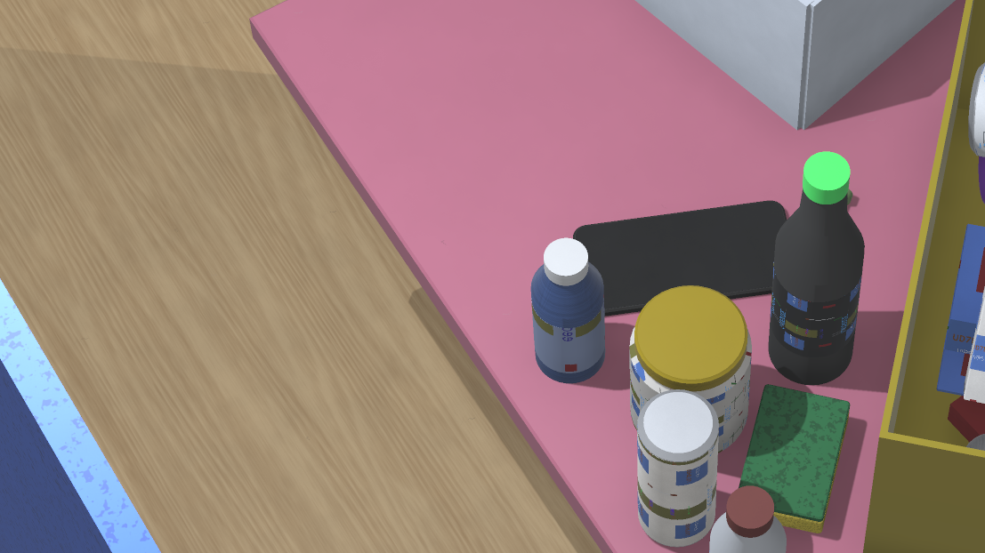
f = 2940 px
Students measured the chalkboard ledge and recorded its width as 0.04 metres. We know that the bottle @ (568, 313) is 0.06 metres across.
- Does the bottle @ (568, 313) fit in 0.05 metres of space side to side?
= Nope
